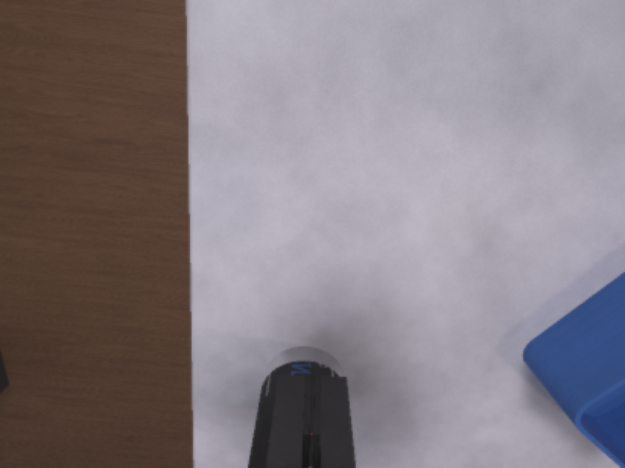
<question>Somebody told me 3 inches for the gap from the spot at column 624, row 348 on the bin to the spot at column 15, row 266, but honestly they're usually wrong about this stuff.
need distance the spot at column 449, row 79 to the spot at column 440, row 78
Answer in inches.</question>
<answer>I get 0.2 inches.</answer>
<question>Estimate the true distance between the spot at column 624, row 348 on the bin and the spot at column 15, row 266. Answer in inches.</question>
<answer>It comes to 57.8 inches.</answer>
